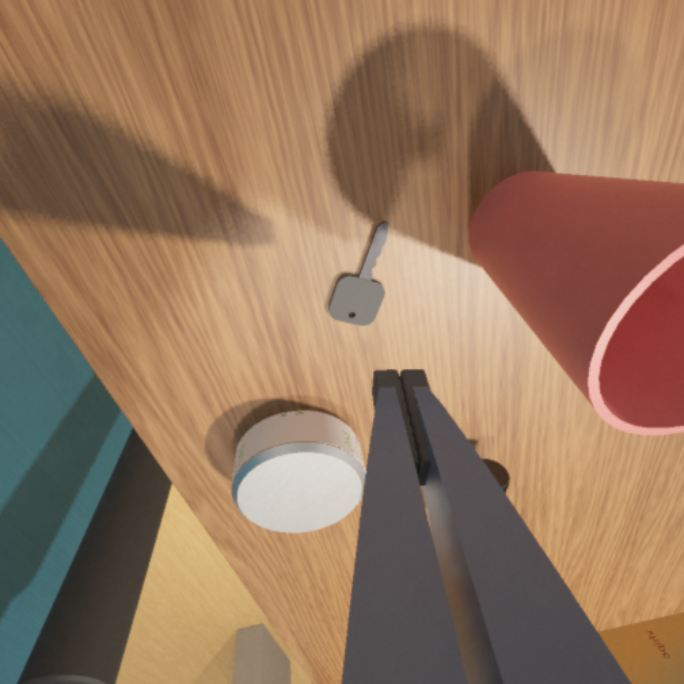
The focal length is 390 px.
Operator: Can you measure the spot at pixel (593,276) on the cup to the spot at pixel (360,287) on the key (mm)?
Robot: They're about 112 mm apart.
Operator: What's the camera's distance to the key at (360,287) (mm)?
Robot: Roughly 204 mm from the viewpoint.
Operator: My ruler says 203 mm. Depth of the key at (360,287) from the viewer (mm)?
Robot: That's given as 203 mm.
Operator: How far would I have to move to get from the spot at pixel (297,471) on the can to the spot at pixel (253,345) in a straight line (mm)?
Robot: Straight line: 79 mm.
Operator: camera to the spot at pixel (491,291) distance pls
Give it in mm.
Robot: That's 220 mm.
